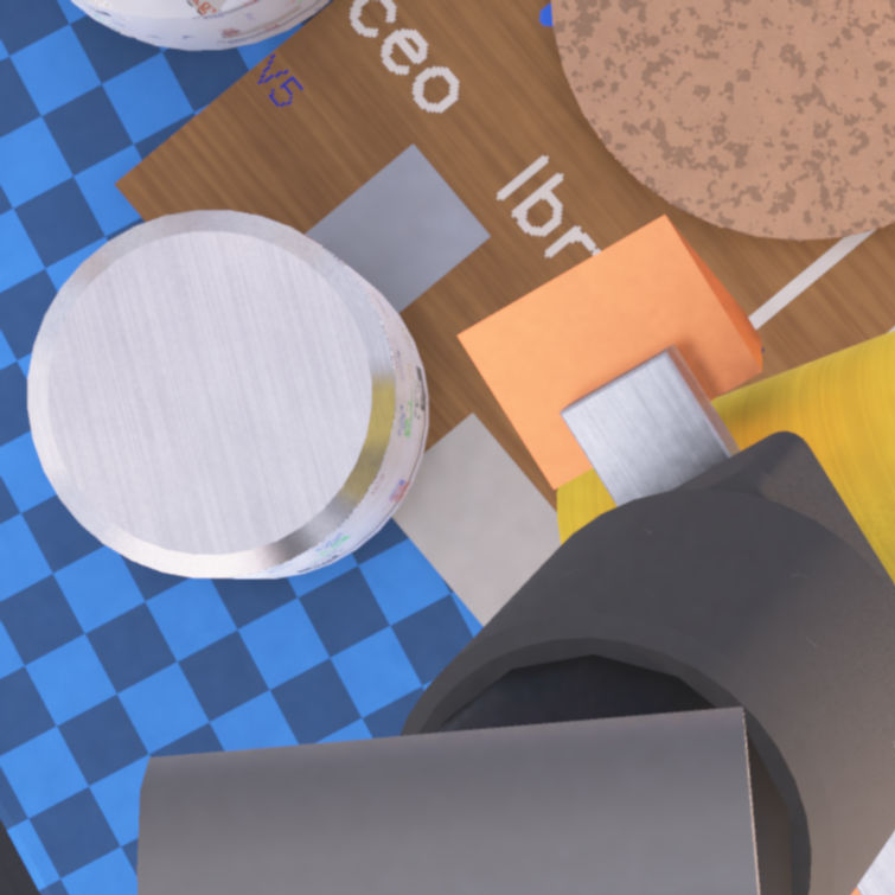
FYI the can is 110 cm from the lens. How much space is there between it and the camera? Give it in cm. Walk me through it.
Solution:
Distance from the camera ≈ 110.0 cm, as given
So the depth is 110.0 cm.
